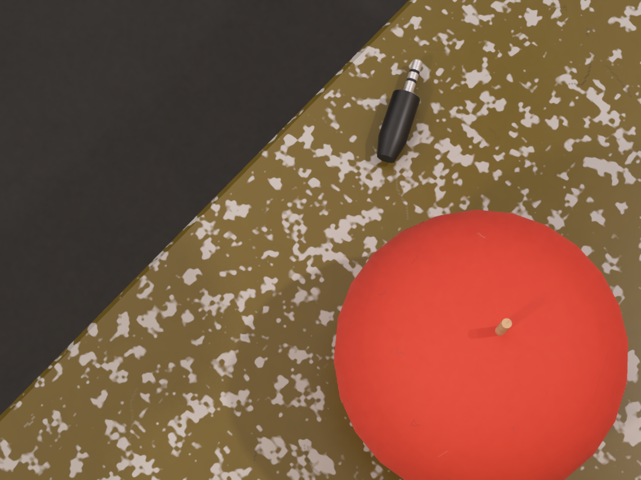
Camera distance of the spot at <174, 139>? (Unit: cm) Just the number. 133.1
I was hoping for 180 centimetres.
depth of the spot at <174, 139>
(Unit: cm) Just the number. 133.1
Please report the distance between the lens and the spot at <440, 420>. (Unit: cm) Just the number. 27
